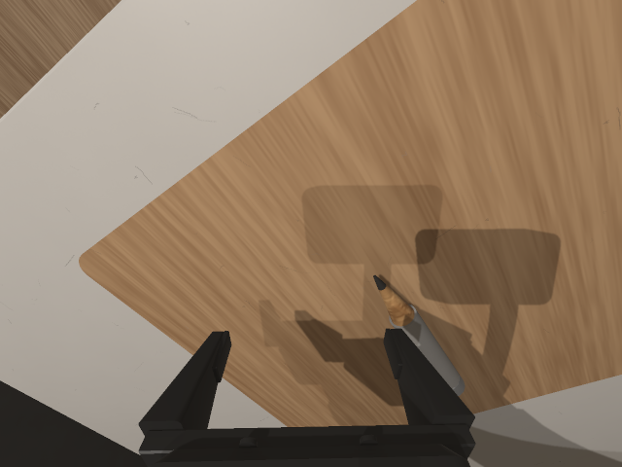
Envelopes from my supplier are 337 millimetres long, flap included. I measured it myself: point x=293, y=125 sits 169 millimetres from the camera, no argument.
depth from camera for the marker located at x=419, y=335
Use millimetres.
227 millimetres

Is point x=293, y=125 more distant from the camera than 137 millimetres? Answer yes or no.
Yes

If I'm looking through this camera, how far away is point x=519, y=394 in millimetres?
307 millimetres

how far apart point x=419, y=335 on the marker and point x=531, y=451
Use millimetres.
345 millimetres

